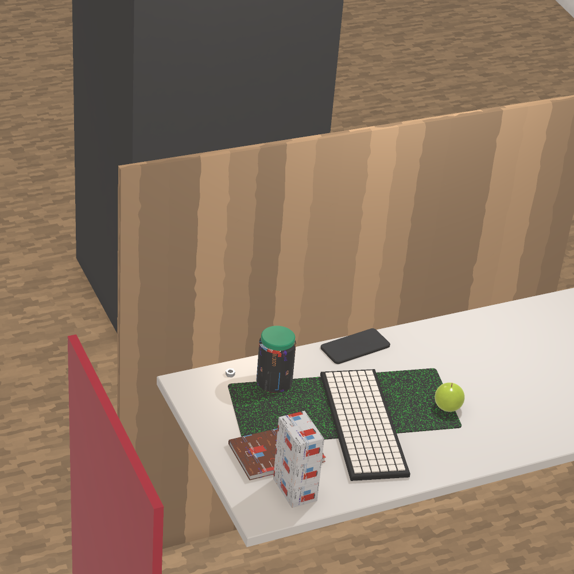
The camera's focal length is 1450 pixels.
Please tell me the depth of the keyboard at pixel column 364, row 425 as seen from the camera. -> 3.22 m from the camera.
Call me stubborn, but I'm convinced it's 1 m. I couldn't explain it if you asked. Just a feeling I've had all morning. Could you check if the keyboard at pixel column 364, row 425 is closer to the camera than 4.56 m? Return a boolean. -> true
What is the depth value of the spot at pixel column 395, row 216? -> Maybe 3.68 m.
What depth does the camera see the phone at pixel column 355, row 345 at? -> I'd say 3.47 m.
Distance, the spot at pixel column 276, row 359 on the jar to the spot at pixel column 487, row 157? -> 0.85 m
